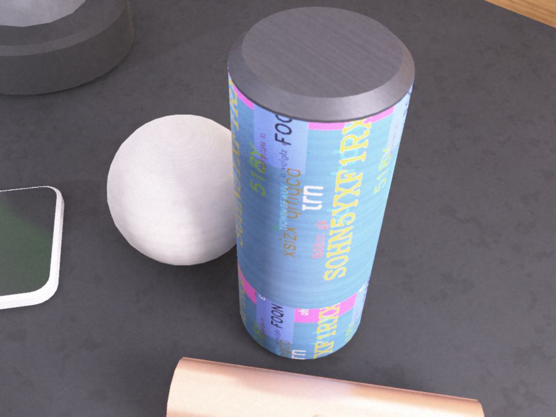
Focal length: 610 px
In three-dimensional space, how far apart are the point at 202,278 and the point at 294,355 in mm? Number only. 60
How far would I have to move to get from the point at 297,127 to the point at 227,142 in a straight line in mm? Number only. 100
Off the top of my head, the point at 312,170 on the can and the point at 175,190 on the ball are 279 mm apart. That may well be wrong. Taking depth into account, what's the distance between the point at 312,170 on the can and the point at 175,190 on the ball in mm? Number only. 85
